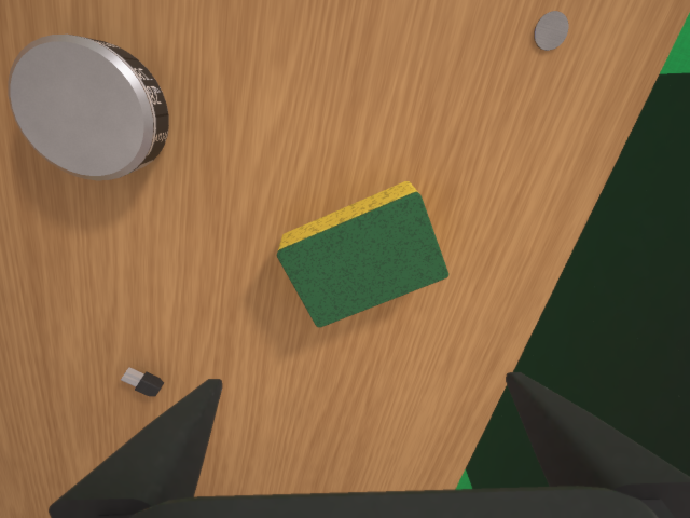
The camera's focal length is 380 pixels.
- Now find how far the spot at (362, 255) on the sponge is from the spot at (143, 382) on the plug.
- About 24.2 cm.
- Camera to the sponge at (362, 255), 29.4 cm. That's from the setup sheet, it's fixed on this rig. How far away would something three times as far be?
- Going by the figure you gave, it's 88.2 cm.
